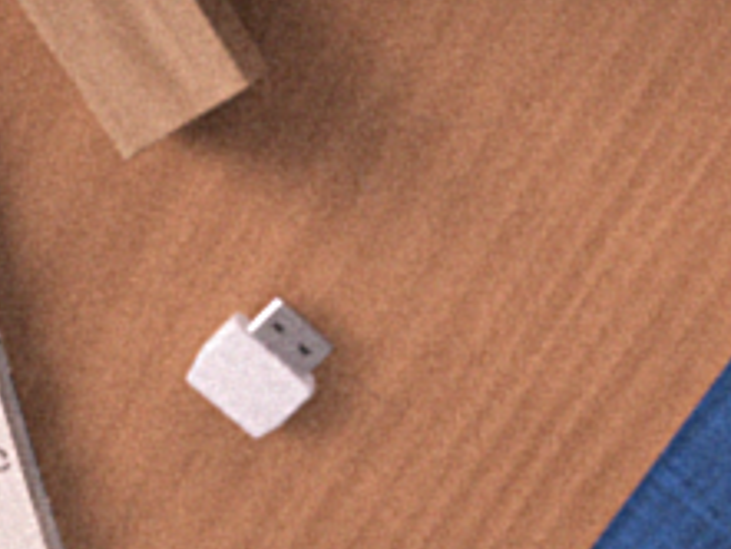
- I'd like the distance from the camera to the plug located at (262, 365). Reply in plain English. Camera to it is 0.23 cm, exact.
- Roughly 0.23 m. The 0.23 cm figure must have the wrong number or unit.
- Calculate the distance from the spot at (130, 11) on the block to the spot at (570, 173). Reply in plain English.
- It's about 0.097 m.
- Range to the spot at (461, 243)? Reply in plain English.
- The depth is 0.23 m.
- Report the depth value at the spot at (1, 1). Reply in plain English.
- Its depth is about 0.217 m.
